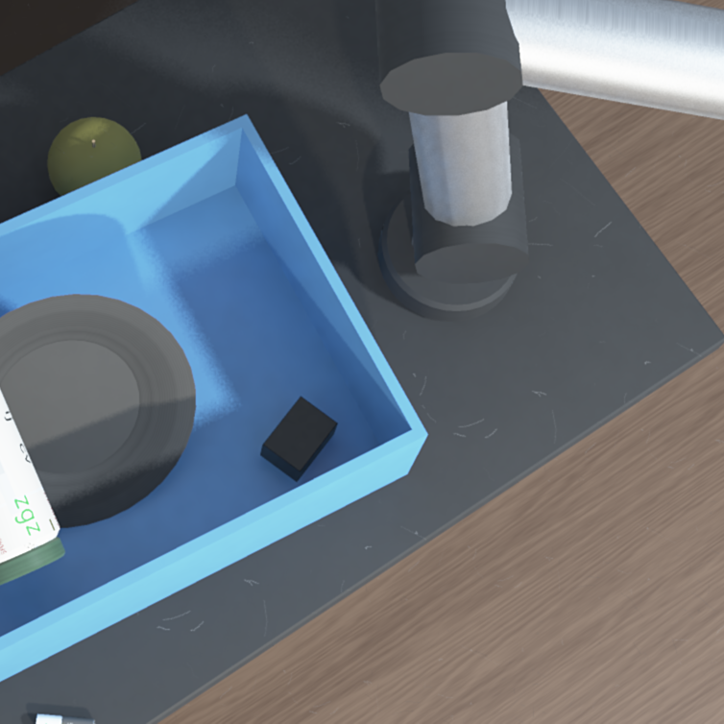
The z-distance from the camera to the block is 1.55 metres.
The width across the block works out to 0.04 metres.
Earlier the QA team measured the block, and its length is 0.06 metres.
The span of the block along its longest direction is 0.06 metres.
